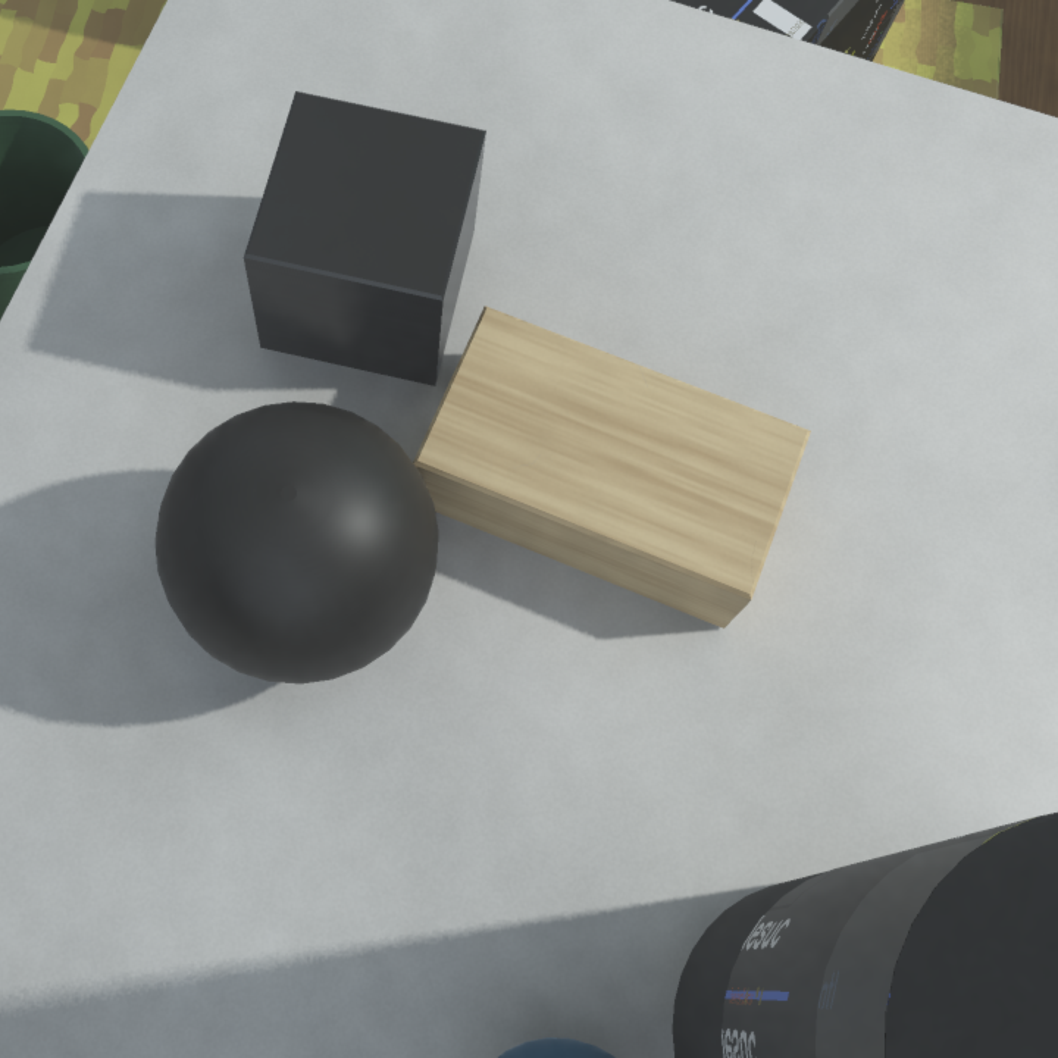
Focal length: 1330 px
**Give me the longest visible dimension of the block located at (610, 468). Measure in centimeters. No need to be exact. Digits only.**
7

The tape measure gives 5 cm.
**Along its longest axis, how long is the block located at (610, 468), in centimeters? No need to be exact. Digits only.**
5

